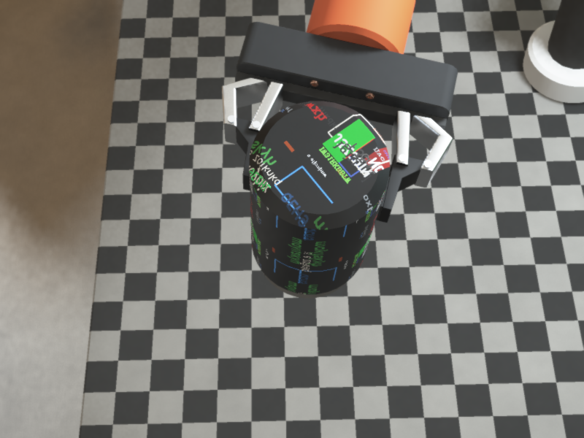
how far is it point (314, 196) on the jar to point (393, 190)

~82 mm.

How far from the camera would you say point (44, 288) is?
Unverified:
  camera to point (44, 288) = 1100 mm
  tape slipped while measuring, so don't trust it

~1865 mm.

